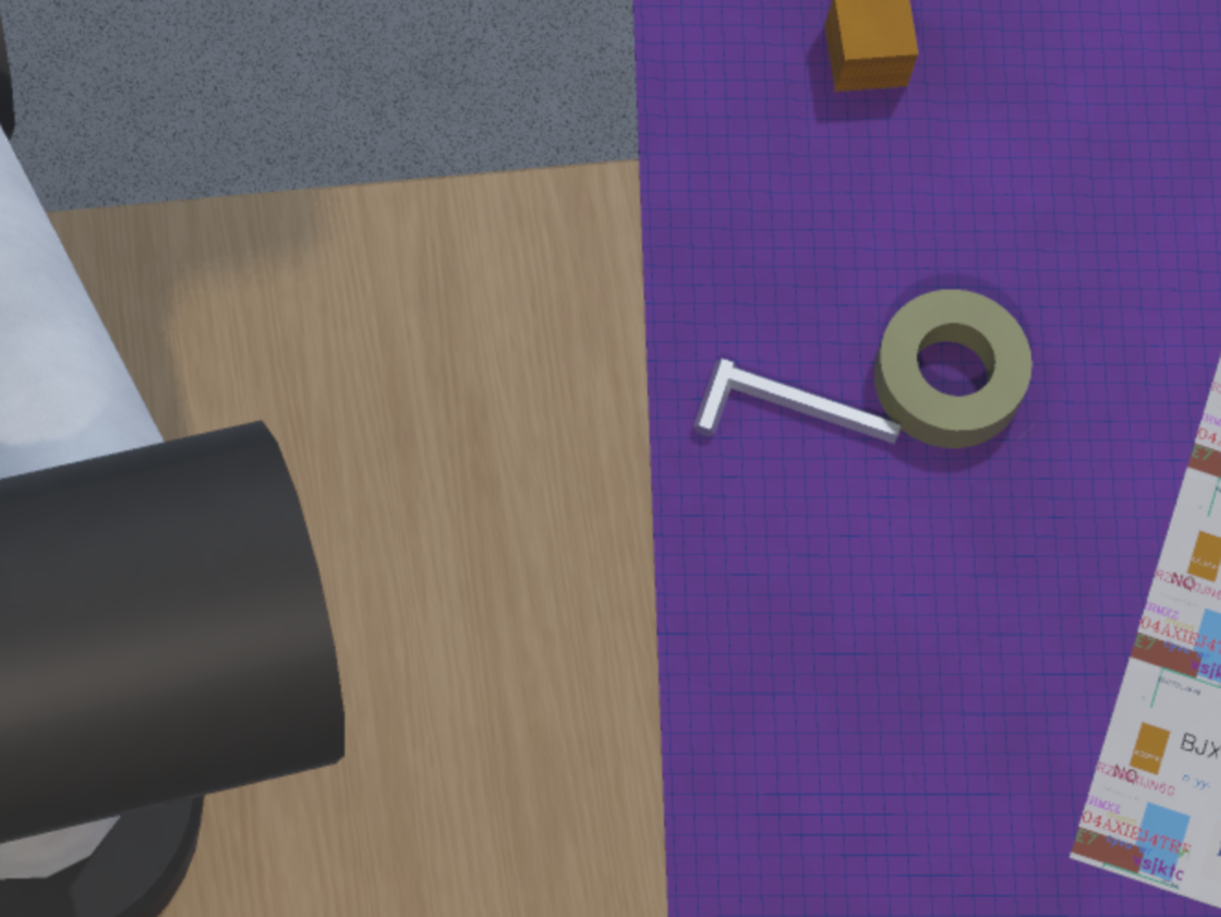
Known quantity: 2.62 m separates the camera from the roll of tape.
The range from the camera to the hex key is 2.61 m.
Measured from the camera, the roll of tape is 2.62 m away.
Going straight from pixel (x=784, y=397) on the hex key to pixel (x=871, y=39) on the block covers 0.17 m.
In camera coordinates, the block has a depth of 2.65 m.
